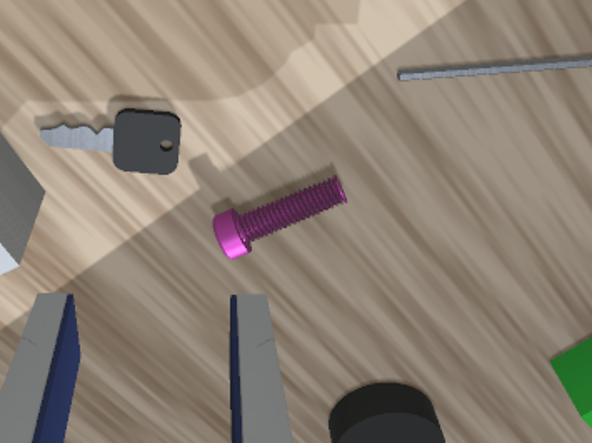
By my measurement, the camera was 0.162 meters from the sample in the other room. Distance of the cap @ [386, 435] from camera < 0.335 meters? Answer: yes
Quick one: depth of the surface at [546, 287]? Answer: approximately 0.277 meters
